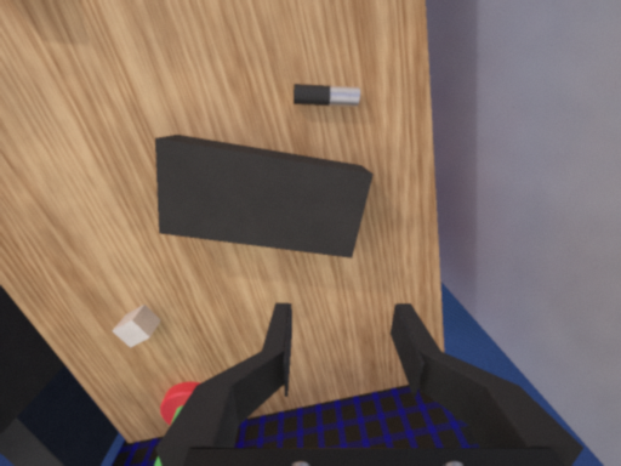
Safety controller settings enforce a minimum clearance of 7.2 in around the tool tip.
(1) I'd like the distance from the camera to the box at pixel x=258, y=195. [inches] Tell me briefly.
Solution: Close to 10.6 in.
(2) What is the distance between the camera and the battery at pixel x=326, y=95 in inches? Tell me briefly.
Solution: Maybe 10.6 in.
